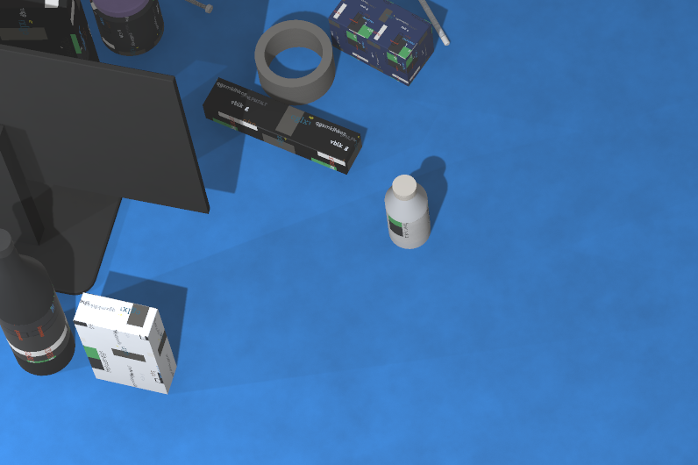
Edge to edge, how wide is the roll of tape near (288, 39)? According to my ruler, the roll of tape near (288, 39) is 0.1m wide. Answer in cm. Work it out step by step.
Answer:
Actual size: about 10.0 cm (your figure)
Answer: 10.0 cm
